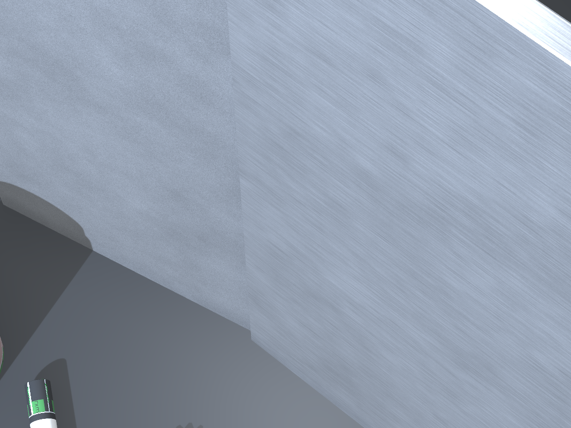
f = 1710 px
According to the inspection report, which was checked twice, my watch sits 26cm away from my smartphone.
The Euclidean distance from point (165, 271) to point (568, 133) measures 60cm.
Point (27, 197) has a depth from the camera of 122cm.
